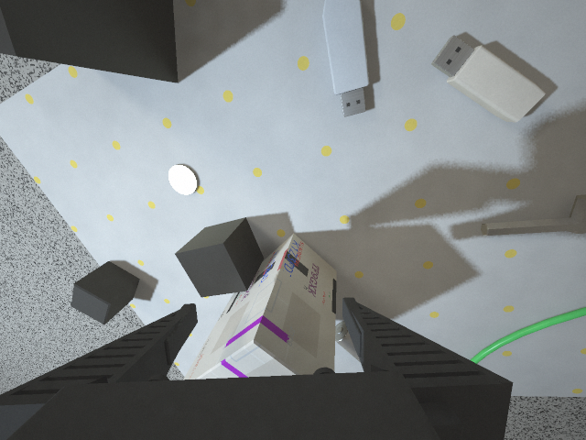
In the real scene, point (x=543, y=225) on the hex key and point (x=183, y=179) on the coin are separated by 9in, point to point.
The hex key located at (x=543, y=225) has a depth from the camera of 5.1in.
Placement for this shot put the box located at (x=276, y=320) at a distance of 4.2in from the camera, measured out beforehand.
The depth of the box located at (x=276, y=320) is 4.2in.
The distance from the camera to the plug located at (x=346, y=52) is 4.5in.
